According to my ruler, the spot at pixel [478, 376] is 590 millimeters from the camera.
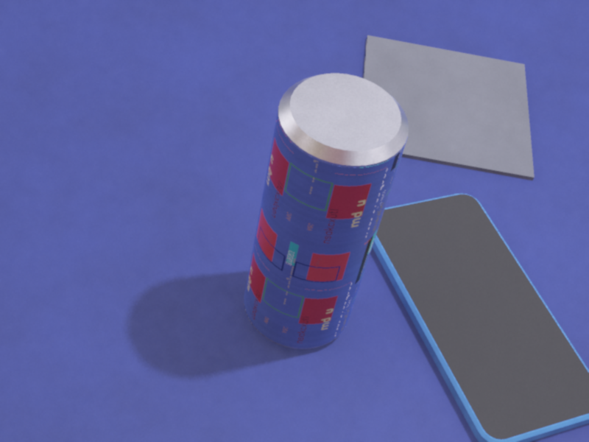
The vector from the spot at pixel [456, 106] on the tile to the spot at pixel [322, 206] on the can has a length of 300 millimeters.
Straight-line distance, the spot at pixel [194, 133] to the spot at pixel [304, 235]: 217 millimeters.
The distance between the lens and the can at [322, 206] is 495 millimeters.
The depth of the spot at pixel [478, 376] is 590 millimeters.
